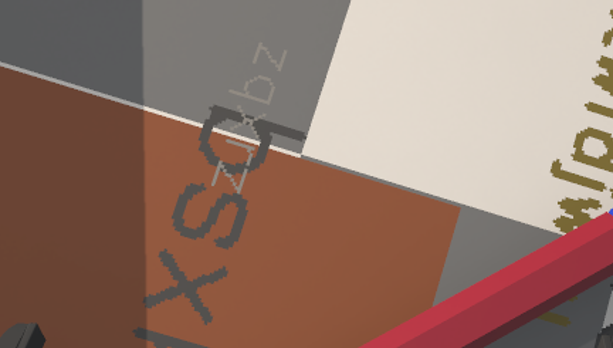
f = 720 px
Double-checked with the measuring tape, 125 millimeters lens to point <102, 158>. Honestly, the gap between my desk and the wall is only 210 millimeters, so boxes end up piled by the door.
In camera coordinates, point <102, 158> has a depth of 125 millimeters.
